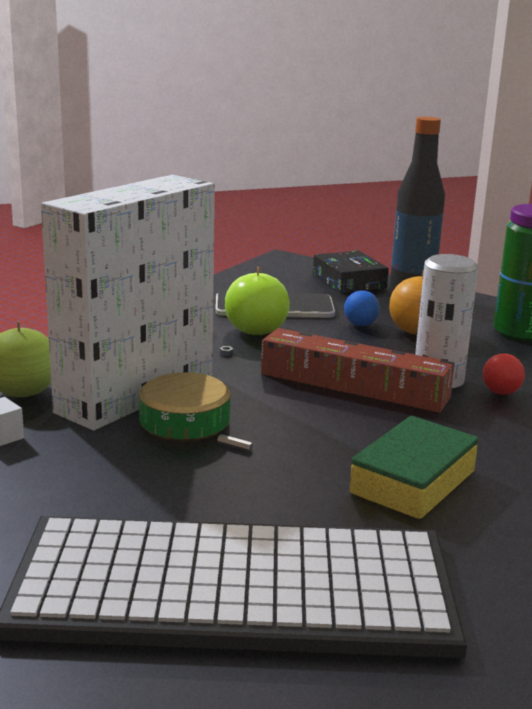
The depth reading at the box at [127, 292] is 0.87 m.
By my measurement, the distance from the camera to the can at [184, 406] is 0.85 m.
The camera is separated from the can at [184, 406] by 0.85 m.
